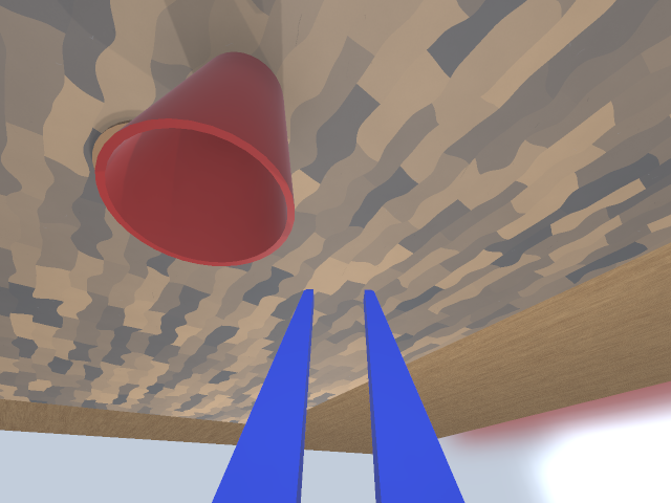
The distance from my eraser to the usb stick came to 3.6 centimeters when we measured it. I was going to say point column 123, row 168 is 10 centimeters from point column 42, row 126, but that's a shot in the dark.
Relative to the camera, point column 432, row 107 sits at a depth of 20.3 centimeters.
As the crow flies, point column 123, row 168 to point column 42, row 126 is 14.4 centimeters.
